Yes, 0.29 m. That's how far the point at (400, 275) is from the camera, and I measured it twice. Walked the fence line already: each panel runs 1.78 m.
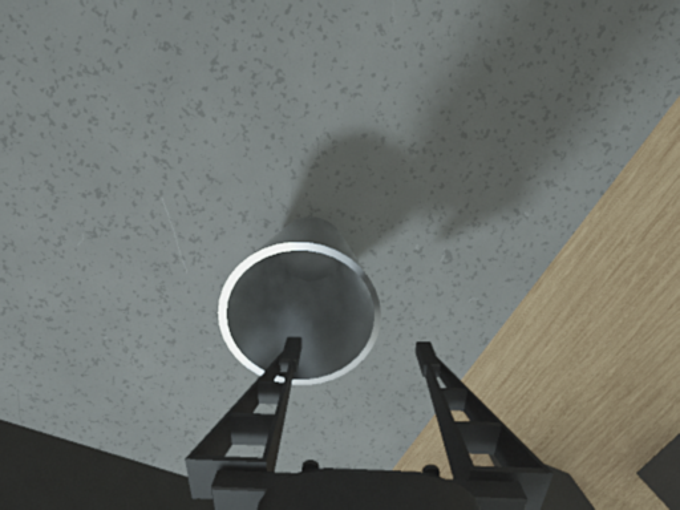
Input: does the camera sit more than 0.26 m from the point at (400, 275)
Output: yes
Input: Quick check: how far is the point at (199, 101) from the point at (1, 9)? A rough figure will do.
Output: about 0.13 m
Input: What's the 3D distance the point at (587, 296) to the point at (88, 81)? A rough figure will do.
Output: about 1.48 m
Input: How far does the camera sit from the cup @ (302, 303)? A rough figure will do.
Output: about 0.25 m
